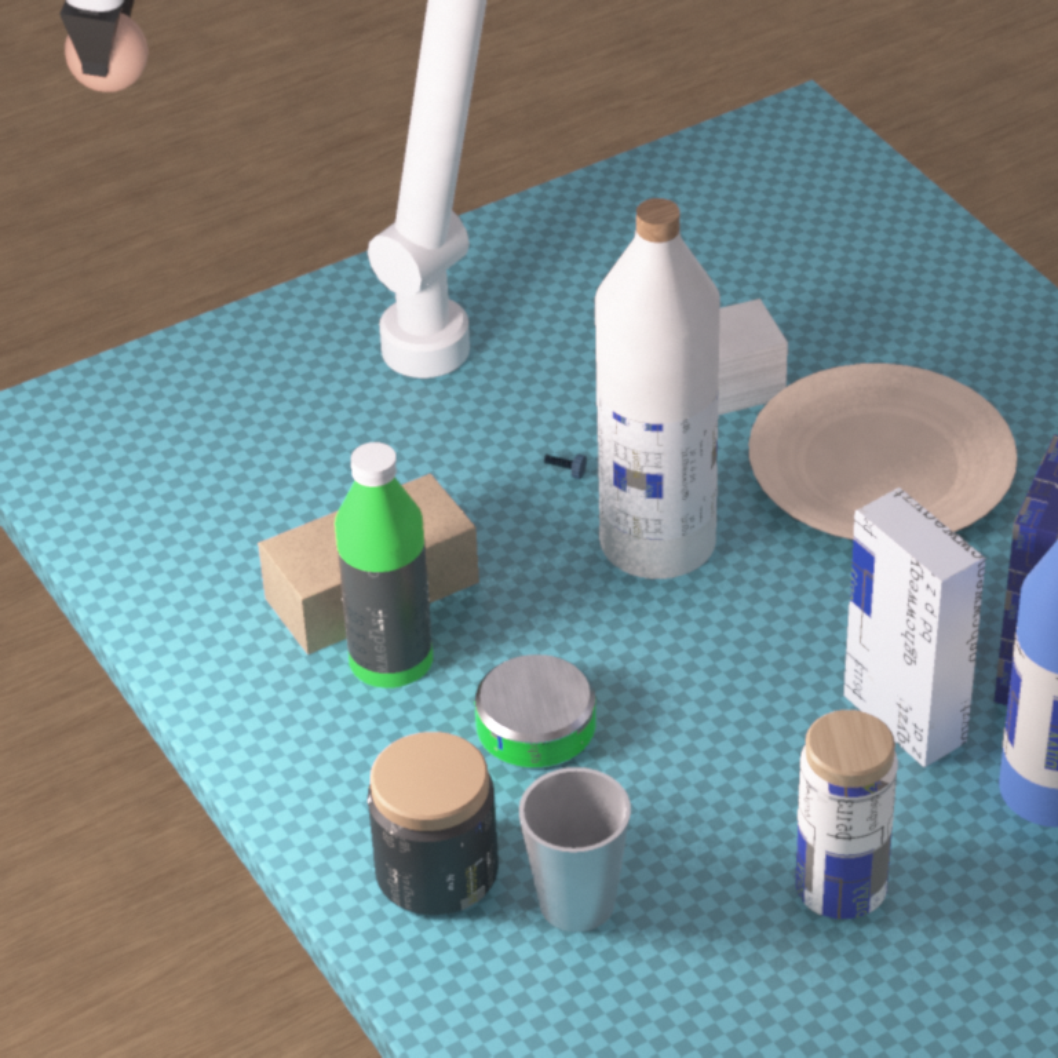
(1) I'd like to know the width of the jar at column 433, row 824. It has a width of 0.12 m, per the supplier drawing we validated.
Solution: 0.12 m
